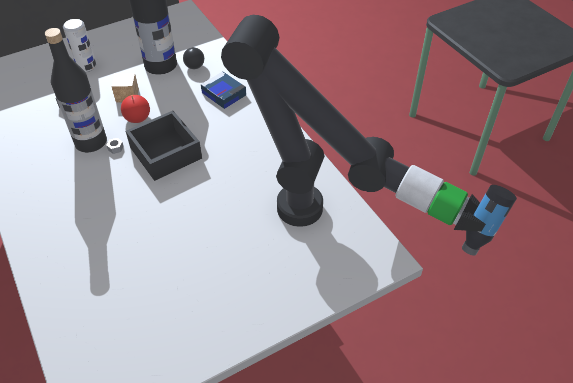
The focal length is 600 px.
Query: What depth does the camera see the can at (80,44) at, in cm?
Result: Approx. 151 centimetres.
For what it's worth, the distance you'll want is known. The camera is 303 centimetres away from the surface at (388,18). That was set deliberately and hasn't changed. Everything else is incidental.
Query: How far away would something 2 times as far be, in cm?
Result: 606 centimetres.
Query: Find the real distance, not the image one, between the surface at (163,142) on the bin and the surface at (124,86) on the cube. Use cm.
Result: Approx. 19 centimetres.
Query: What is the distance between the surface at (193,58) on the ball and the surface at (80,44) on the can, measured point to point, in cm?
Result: Approx. 29 centimetres.
